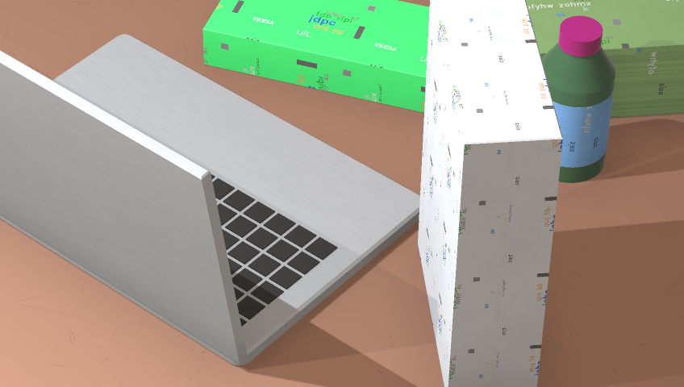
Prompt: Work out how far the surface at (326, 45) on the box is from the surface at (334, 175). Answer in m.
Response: Roughly 0.12 m

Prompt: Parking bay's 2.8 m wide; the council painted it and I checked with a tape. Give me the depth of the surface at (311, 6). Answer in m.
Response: Roughly 1.73 m

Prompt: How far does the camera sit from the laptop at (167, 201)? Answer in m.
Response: Roughly 1.4 m

